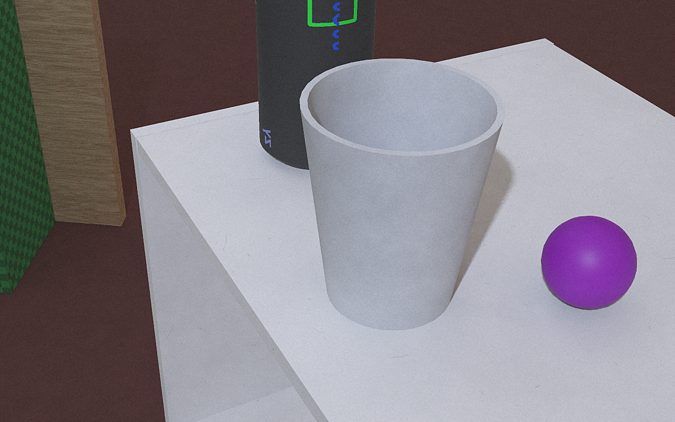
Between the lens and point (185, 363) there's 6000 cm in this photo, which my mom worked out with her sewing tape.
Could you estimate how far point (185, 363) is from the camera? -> About 61.8 cm, going by the photo. Is 6000 cm a typo?
